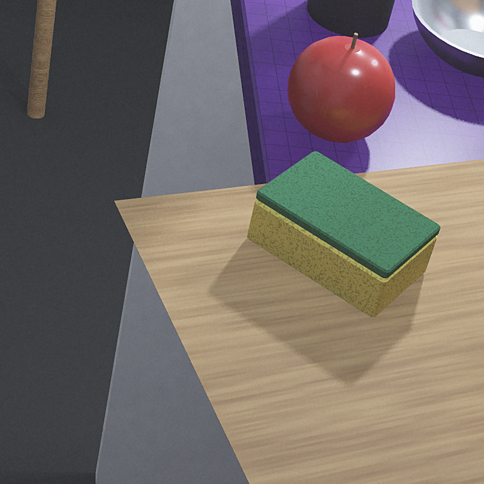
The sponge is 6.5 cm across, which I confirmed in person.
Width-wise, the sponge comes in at 6.5 cm.
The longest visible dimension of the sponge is 9.8 cm.
